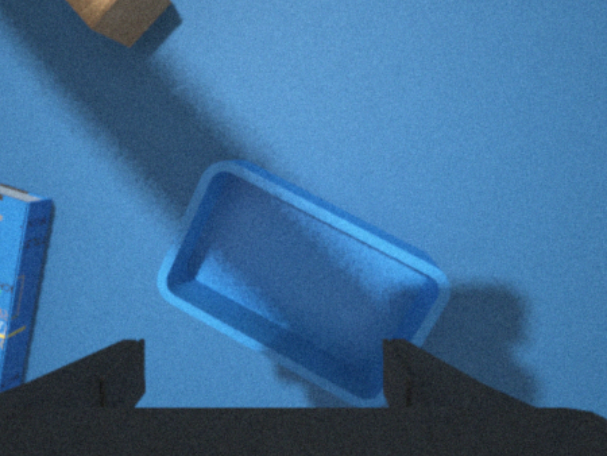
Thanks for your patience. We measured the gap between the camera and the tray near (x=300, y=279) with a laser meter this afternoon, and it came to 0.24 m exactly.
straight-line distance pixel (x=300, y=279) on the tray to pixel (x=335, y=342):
0.046 m
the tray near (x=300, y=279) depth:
0.24 m
